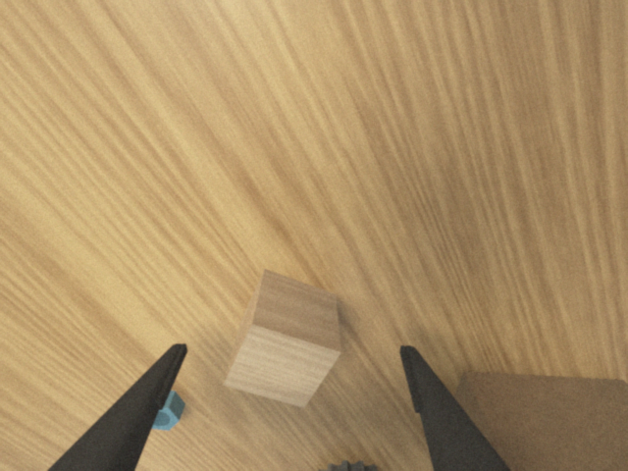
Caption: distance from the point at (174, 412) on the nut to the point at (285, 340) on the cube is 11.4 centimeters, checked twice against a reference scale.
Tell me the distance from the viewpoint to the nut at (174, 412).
around 20.1 centimeters
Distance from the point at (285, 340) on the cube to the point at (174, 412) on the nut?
11.4 centimeters
